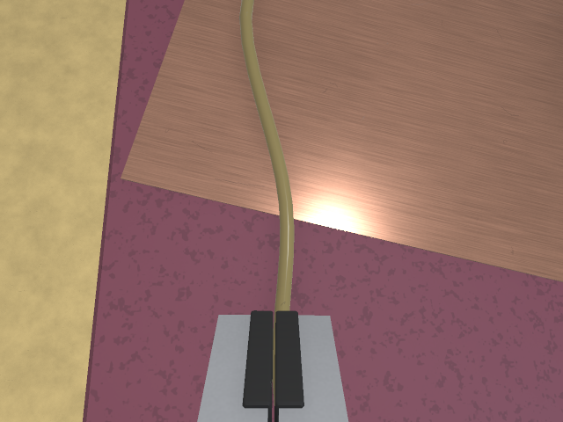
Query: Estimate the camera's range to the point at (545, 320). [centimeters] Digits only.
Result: 14.8
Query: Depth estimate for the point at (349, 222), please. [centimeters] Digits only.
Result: 14.9
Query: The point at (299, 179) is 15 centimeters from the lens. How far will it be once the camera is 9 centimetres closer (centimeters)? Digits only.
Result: 6
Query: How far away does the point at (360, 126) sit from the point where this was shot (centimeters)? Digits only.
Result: 16
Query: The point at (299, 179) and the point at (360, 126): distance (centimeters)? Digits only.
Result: 3.8
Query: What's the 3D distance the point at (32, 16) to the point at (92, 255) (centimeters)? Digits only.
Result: 72.9
